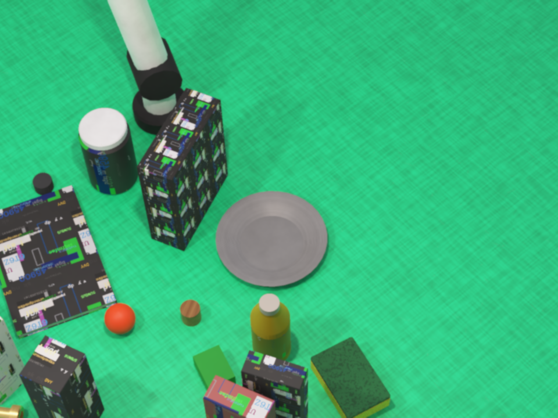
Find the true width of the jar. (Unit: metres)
0.08 m.
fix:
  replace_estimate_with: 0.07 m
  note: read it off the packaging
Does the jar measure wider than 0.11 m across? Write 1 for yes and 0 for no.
0
